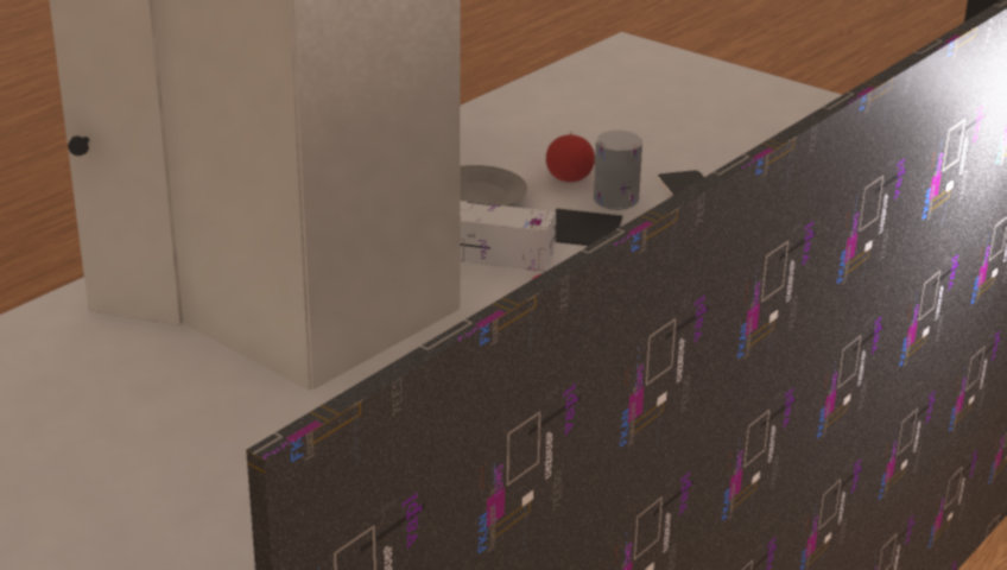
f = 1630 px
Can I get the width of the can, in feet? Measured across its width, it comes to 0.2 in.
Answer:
About 0.2 ft, going by the photo. Is 0.2 in a typo?
